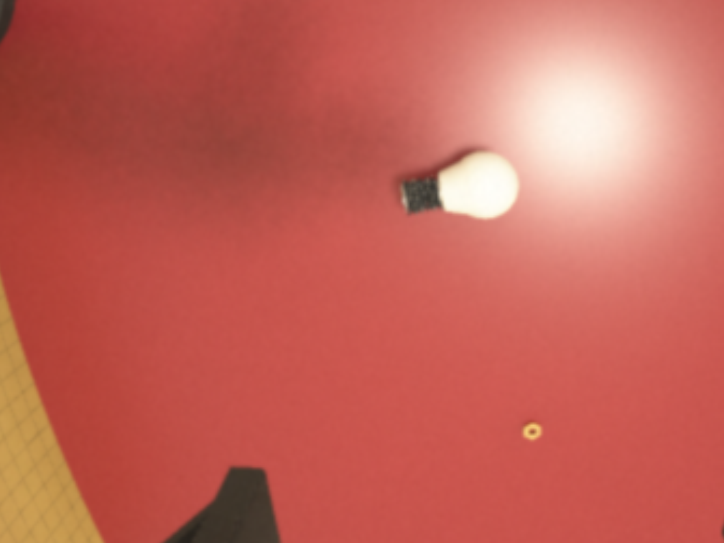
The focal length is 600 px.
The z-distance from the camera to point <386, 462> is 0.494 meters.
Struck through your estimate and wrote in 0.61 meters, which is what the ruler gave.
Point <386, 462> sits 0.61 meters from the camera.
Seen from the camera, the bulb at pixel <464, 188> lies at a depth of 0.461 meters.
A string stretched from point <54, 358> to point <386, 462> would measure 0.403 meters.
